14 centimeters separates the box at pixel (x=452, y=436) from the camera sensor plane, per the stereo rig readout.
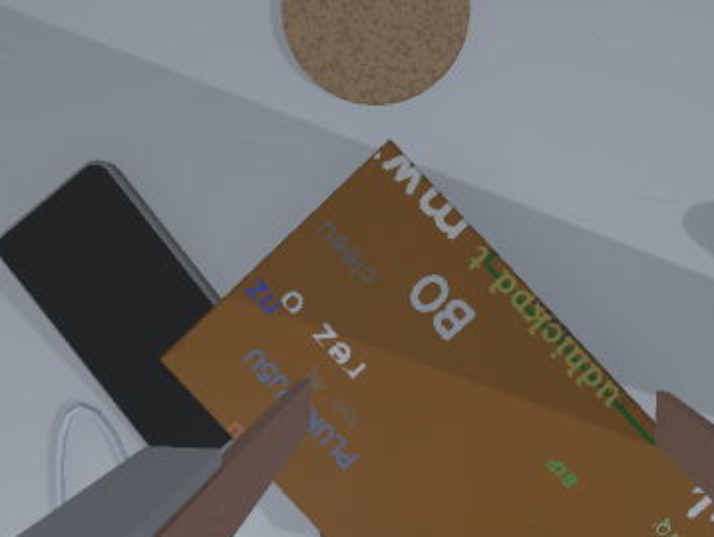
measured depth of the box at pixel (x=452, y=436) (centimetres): 14
